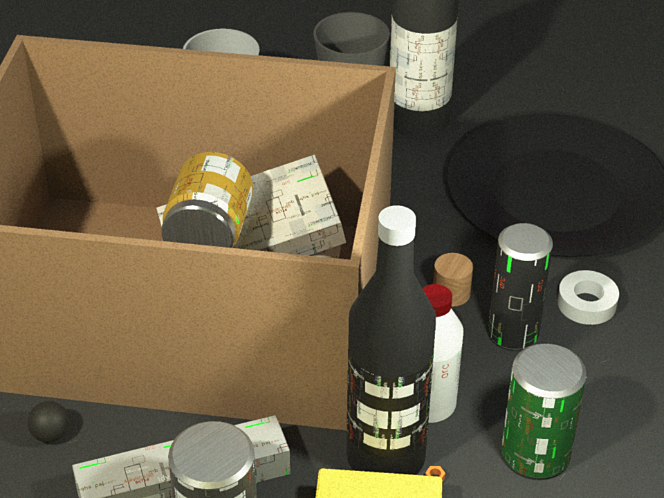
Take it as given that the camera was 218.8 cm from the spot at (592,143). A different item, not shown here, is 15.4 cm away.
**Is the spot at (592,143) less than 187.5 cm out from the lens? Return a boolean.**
False

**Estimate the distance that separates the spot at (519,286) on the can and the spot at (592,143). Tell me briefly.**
Straight line: 48 cm.

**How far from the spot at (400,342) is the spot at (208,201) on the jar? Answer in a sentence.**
It comes to 34 cm.

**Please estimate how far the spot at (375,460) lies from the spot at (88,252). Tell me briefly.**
Straight line: 42.5 cm.

